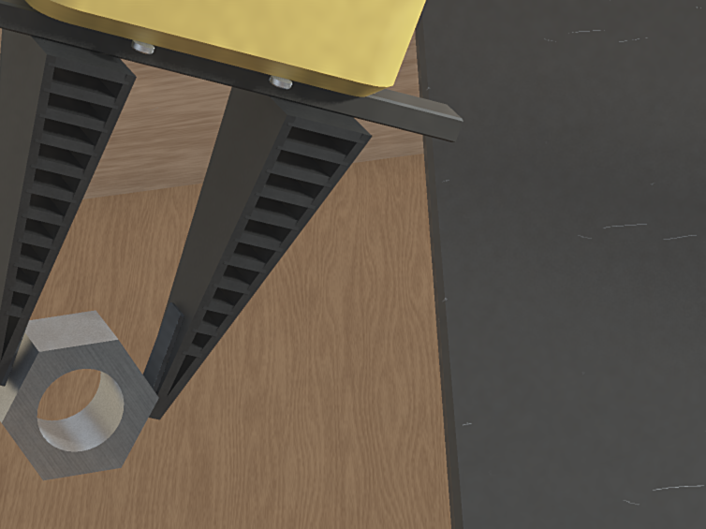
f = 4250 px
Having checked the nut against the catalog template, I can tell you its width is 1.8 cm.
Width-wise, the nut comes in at 1.8 cm.
